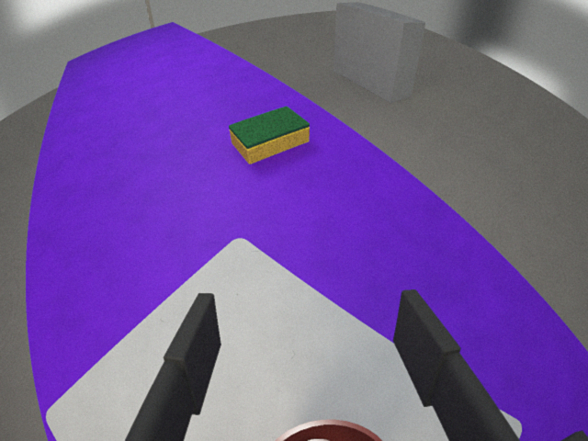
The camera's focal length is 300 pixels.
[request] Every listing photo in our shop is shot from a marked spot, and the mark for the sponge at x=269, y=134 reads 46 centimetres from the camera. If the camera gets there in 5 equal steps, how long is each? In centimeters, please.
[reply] 9.2 centimetres
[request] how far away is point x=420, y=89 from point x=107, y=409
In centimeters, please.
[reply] roughly 308.7 centimetres
